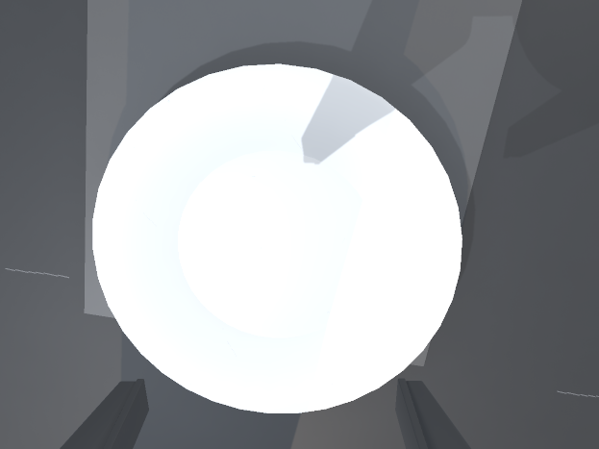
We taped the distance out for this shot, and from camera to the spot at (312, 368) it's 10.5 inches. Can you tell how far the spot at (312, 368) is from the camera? 10.5 inches
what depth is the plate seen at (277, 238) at 9.9 inches
